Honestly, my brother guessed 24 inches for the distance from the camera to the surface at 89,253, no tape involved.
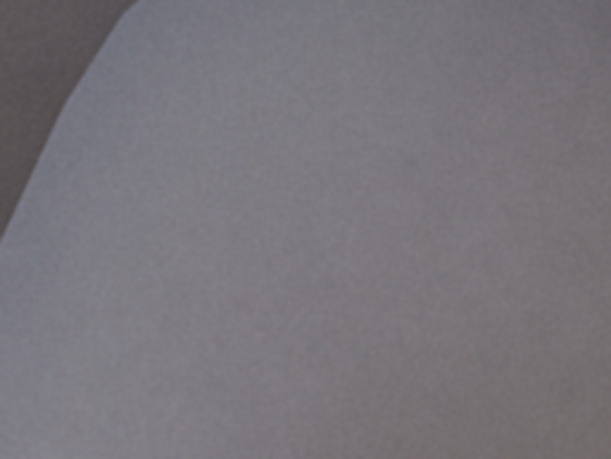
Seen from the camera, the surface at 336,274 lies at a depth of 6 inches.
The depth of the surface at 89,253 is 7 inches.
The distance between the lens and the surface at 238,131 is 6 inches.
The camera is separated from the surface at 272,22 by 6 inches.
